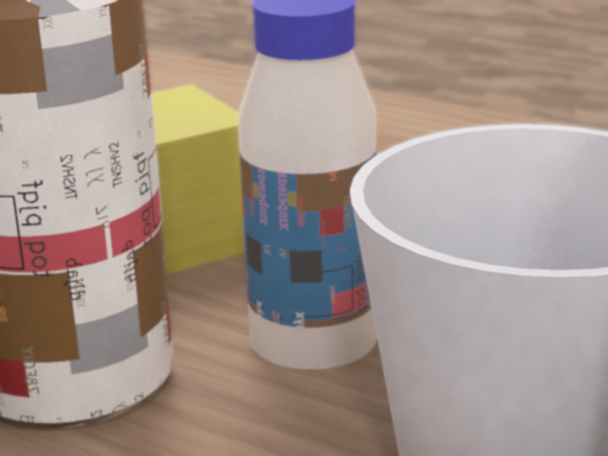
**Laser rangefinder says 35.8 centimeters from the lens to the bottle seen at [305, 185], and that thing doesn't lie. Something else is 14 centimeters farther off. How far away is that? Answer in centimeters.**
49.8 centimeters

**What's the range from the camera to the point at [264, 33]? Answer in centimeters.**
35 centimeters

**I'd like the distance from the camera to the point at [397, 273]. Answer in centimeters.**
27.6 centimeters

